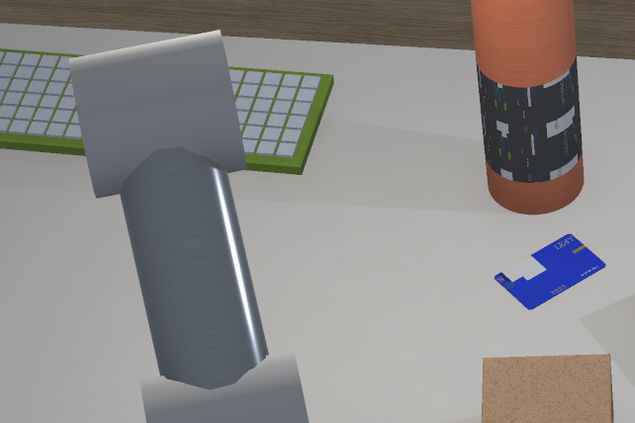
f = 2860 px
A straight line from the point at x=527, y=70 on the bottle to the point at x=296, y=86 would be 0.33 meters long.
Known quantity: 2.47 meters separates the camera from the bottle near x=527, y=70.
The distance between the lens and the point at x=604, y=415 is 2.31 meters.
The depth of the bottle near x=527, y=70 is 2.47 meters.
